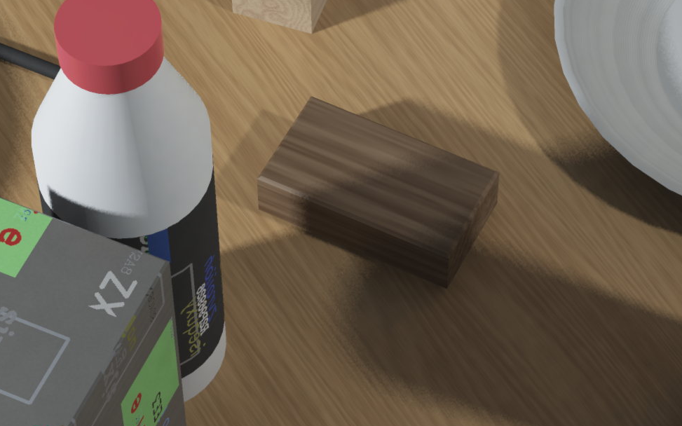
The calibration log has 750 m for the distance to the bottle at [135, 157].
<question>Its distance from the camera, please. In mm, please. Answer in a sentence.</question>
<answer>It looks closer to 754 millimeters, so I'd double-check that 750 m.</answer>
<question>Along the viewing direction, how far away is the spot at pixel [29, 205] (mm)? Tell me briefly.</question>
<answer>905 millimeters, roughly.</answer>
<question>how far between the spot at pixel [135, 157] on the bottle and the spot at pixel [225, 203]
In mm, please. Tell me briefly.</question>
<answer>Straight line: 153 millimeters.</answer>
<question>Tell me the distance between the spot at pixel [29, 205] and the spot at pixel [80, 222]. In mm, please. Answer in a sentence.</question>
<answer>I get 135 millimeters.</answer>
